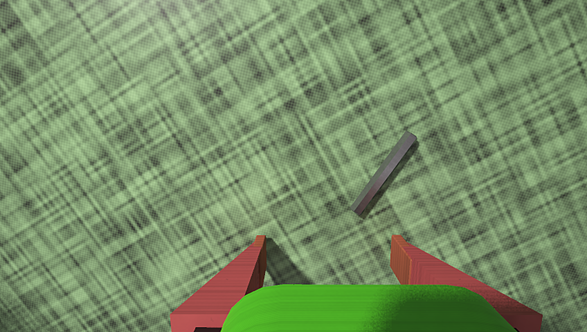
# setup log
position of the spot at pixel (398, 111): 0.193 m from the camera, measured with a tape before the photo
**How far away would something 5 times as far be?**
0.965 m

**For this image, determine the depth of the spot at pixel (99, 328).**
0.228 m

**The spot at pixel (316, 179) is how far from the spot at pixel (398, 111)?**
0.071 m

